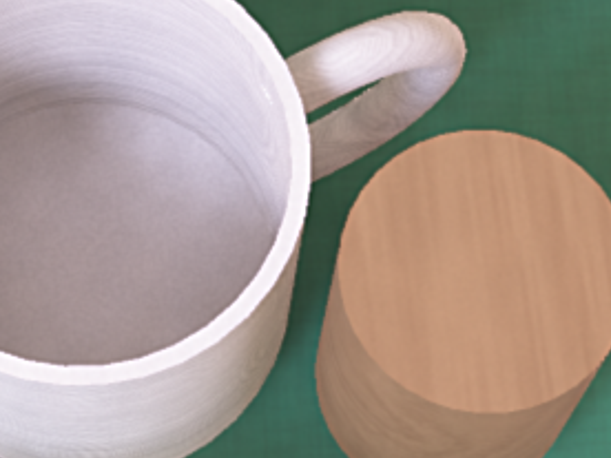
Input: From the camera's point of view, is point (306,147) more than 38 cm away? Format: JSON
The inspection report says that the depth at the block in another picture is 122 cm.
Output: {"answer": true}
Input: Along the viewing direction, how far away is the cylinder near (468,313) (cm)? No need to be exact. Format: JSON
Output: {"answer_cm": 50}
